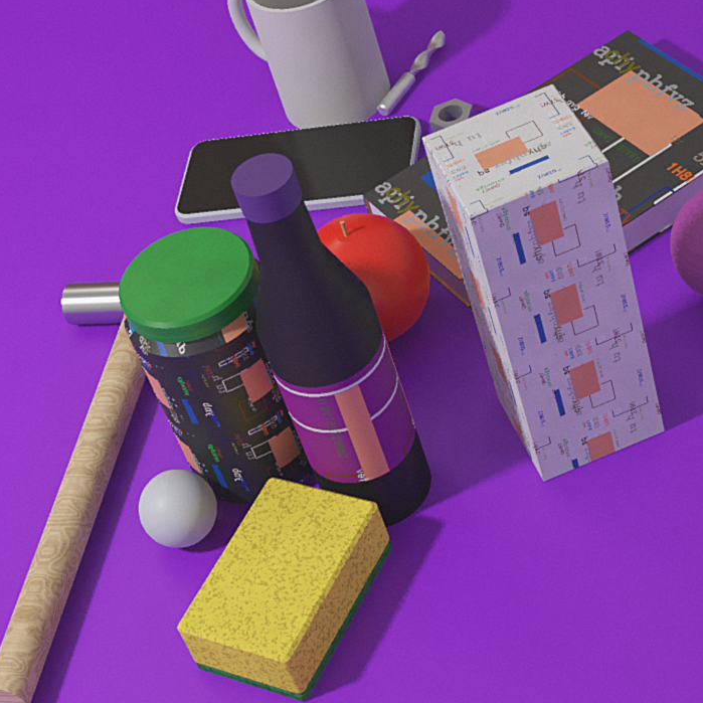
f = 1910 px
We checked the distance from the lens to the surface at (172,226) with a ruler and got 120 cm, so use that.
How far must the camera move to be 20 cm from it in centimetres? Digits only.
100
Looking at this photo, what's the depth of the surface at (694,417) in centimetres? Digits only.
98.7
